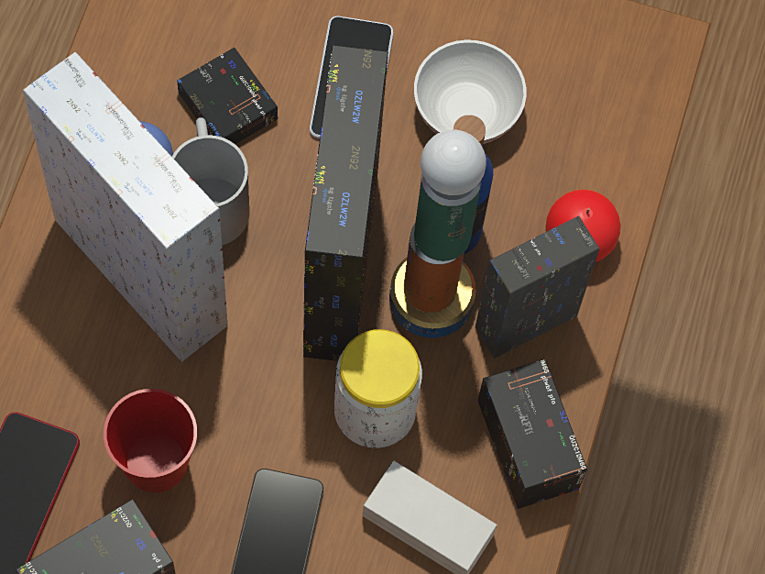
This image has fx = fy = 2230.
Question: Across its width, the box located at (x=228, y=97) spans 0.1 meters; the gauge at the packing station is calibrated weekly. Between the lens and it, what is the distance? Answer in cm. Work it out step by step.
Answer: Physical span ≈ 10.0 cm (your figure)
Opposite edges: (202, 117), (256, 78)
Span in the image = √((256 − 202)² + (117 − 78)²) = 67 px
Distance from the camera = focal length × physical span ÷ span in the image = 2230 × 10.0 ÷ 67 = 332.8 cm
